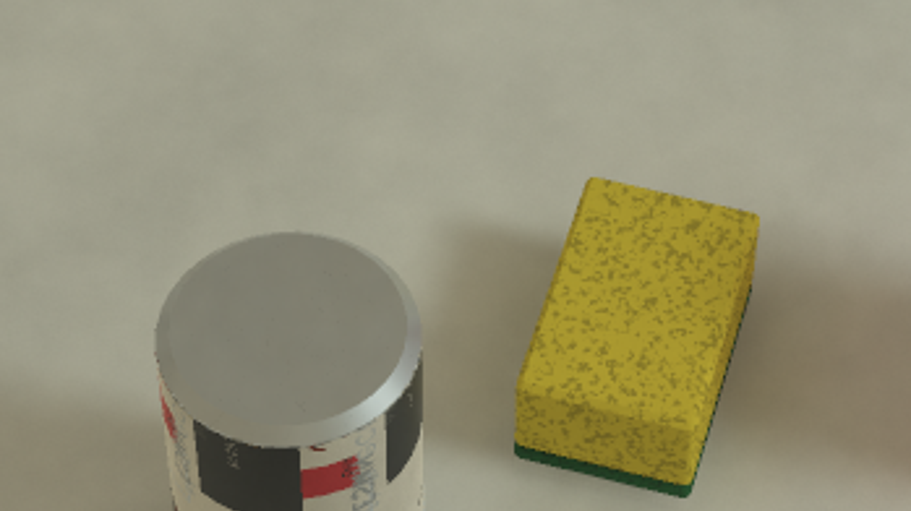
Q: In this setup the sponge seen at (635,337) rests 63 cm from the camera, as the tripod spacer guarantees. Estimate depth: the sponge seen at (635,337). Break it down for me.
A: Depth = 63.0 cm (given)
There's nothing to calculate: the depth is 63.0 cm.
